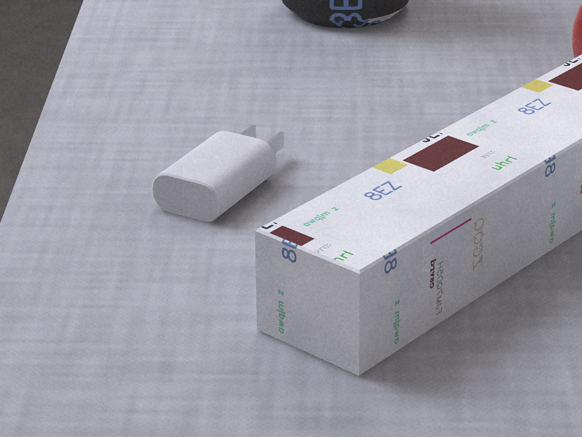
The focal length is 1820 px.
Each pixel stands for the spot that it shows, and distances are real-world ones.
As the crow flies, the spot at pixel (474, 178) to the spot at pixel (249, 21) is 25.8 cm.
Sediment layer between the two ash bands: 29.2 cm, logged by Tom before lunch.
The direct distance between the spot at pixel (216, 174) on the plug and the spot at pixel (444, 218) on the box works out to 11.2 cm.
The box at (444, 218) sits 58.5 cm from the camera.
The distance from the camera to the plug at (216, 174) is 66.5 cm.
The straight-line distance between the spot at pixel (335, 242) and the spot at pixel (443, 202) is 4.5 cm.
